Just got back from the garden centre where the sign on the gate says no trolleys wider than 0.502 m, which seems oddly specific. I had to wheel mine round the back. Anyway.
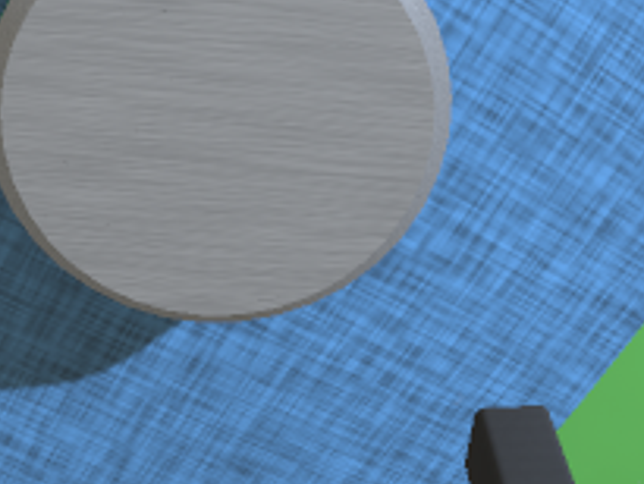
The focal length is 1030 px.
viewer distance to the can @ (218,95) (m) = 0.175
